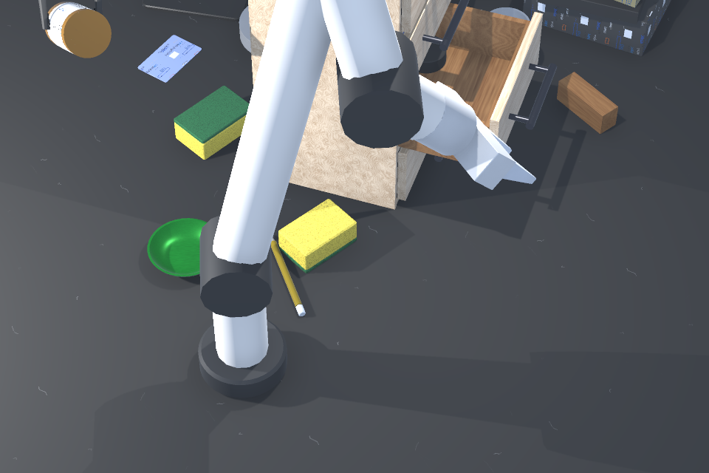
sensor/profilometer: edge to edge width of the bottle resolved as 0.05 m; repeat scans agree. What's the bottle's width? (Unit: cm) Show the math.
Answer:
Real size ≈ 5.0 cm (as stated)
Answer: 5.0 cm
